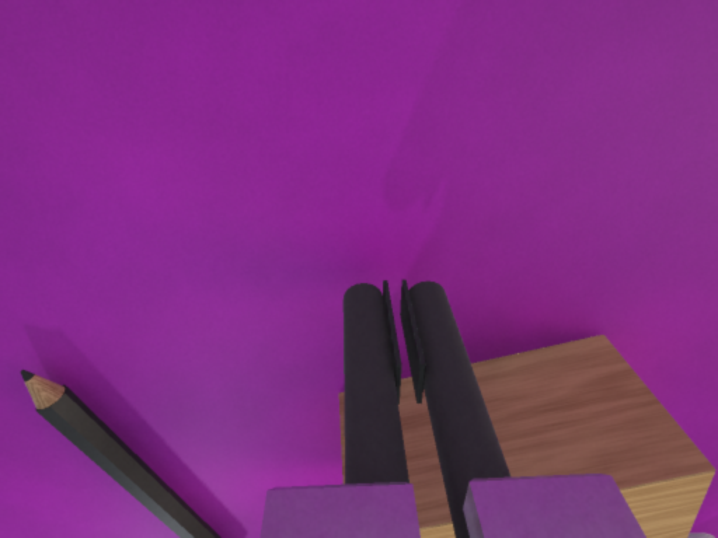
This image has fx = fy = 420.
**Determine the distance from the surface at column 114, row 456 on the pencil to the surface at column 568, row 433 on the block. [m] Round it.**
Around 0.15 m

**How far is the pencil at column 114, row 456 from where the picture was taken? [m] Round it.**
Around 0.15 m

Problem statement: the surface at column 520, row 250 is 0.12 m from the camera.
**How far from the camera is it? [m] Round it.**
0.12 m

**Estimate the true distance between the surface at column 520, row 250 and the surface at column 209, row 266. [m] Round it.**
Around 0.09 m

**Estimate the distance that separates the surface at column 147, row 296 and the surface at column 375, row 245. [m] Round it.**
Around 0.07 m

